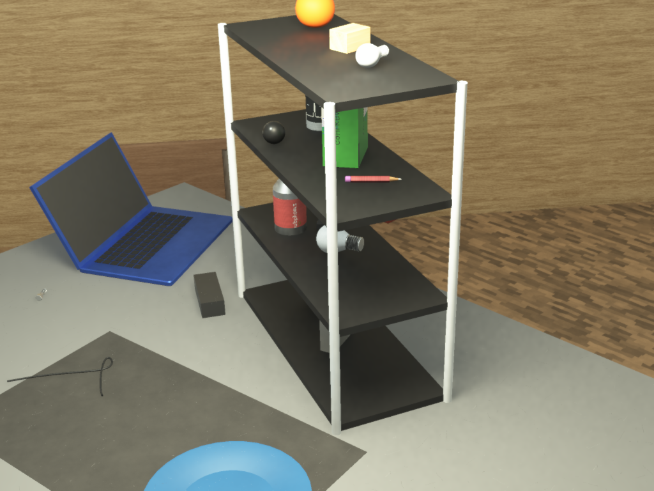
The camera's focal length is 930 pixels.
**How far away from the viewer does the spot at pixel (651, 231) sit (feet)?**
13.4 feet

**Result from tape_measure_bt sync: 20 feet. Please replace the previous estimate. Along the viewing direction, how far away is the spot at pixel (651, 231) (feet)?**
20 feet

